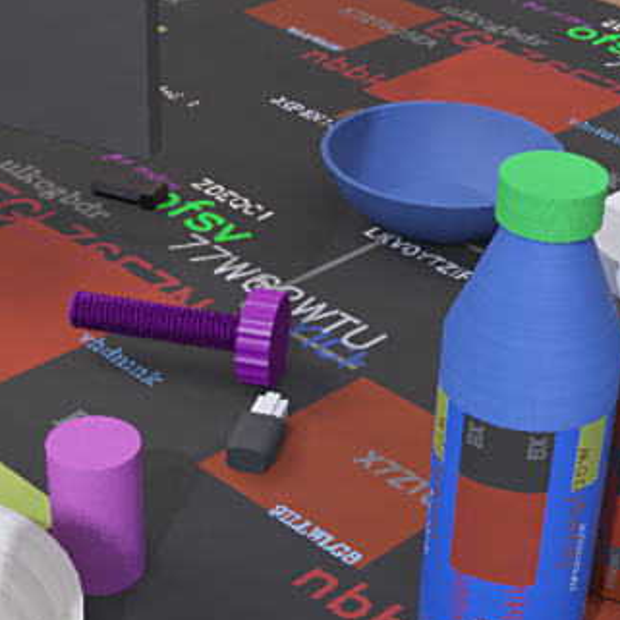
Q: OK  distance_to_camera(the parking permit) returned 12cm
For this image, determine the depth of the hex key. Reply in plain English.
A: The depth of the hex key is 79.5cm.
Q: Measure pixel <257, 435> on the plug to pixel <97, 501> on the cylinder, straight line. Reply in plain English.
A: In the real scene, pixel <257, 435> on the plug and pixel <97, 501> on the cylinder are separated by 9.6cm, point to point.
